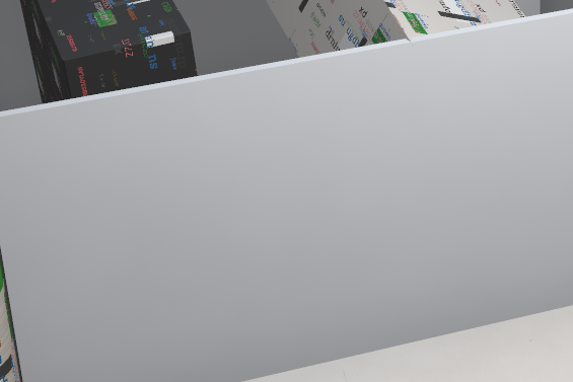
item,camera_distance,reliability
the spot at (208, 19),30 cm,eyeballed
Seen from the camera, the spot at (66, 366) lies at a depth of 84 cm.
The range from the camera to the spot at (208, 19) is 110 cm.
